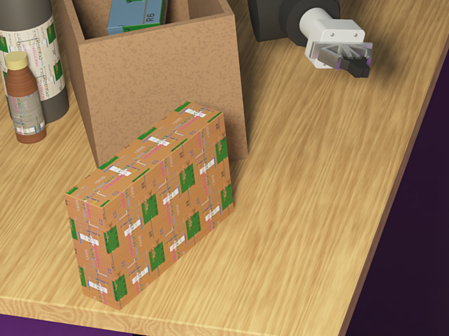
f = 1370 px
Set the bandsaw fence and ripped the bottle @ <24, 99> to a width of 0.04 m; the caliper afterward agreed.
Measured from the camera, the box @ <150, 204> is 1.47 m away.
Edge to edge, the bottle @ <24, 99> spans 0.04 m.
